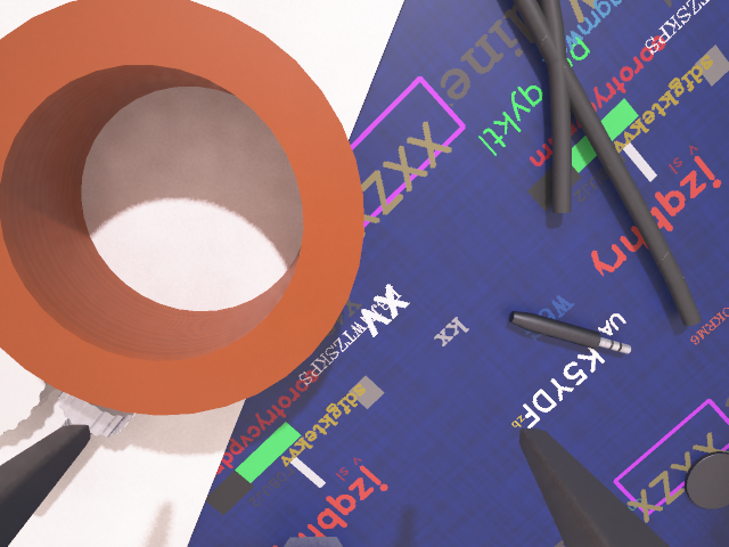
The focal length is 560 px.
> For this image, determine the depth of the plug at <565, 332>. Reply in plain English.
The depth is 8 in.
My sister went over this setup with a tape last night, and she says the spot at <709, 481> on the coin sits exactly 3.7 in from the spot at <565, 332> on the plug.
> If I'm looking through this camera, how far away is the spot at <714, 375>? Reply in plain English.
It's 8.6 in away.
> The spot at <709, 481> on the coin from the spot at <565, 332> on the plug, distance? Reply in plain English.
Straight line: 3.7 in.
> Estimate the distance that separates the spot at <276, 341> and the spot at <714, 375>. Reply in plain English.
I get 6.9 in.
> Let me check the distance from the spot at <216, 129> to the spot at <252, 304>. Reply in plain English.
2.3 in
